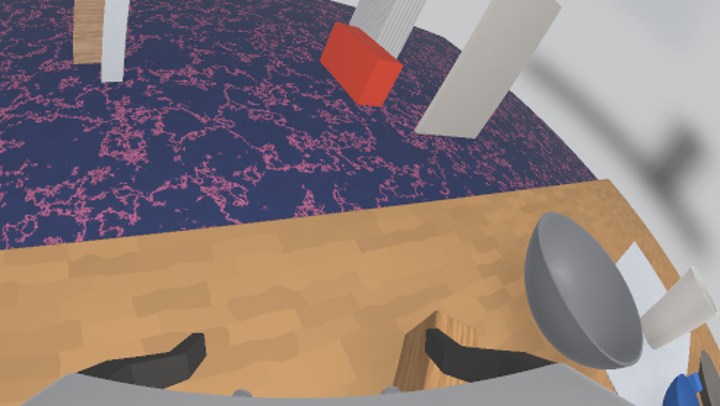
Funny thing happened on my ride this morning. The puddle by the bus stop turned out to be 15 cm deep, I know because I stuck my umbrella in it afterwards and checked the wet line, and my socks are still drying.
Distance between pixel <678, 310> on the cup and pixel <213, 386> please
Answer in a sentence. The segment joining pixel <678, 310> on the cup and pixel <213, 386> has a length of 53.5 cm.
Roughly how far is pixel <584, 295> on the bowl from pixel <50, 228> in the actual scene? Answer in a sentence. Going straight from pixel <584, 295> on the bowl to pixel <50, 228> covers 124.9 cm.
